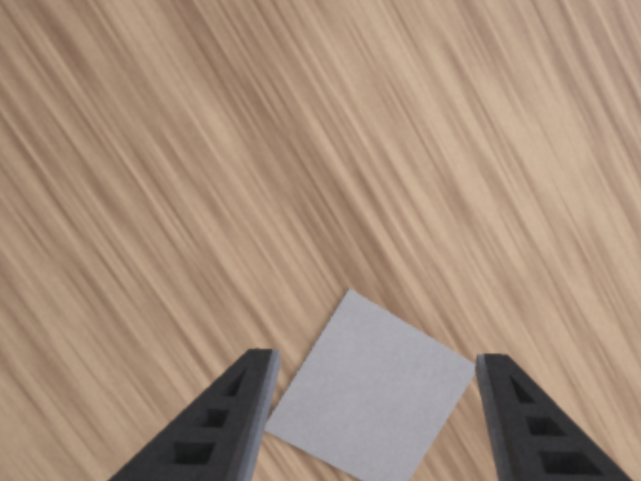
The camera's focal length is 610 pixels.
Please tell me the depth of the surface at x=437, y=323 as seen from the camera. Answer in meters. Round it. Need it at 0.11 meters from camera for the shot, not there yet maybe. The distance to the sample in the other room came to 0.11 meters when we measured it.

0.25 meters.

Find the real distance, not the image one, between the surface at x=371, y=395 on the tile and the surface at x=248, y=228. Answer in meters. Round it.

0.08 meters.

